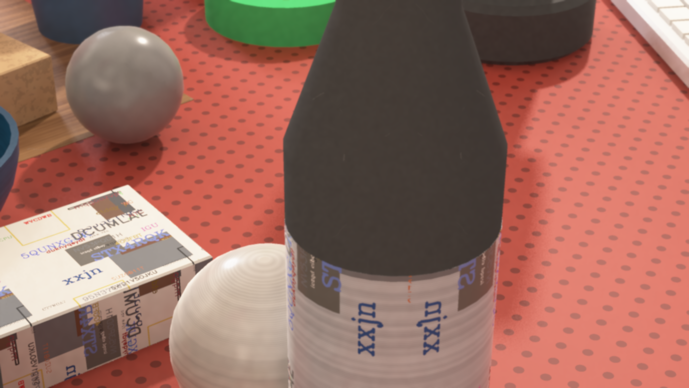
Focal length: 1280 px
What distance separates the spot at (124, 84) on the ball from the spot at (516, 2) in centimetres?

About 22.7 cm apart.

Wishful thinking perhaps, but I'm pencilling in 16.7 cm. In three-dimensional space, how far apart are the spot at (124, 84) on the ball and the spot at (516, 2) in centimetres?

Around 22.7 cm, point to point.

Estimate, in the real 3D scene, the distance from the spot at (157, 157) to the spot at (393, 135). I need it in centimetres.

approx 32.1 cm

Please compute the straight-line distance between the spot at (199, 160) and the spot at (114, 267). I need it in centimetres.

My estimate is 14 cm.

